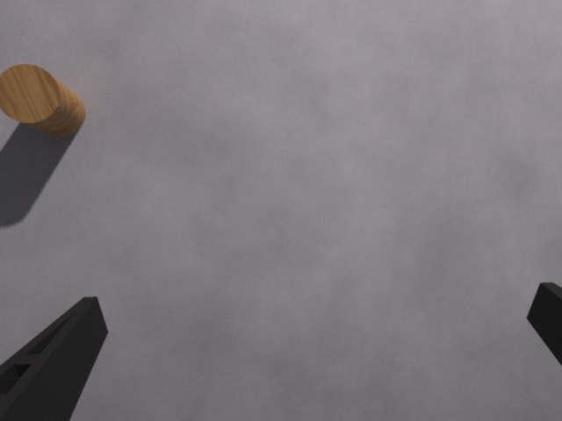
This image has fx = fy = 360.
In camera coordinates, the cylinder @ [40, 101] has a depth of 16cm.
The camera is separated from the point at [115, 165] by 19cm.
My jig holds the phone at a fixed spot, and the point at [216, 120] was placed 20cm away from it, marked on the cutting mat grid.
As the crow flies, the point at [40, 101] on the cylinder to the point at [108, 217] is 6cm.
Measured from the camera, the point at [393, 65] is 22cm away.
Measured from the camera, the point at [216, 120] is 20cm away.
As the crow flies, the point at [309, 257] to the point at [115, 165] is 12cm.
